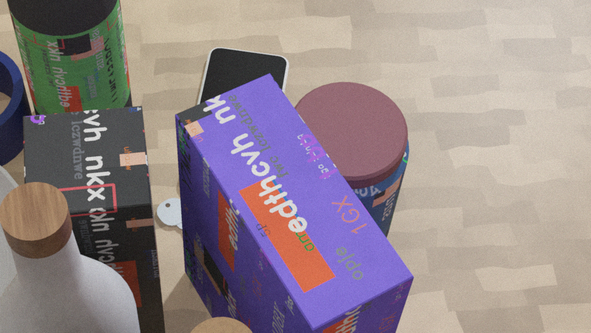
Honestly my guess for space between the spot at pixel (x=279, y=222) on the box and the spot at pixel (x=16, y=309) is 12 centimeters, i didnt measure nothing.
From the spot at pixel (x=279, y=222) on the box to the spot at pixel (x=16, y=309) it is 14.8 centimeters.
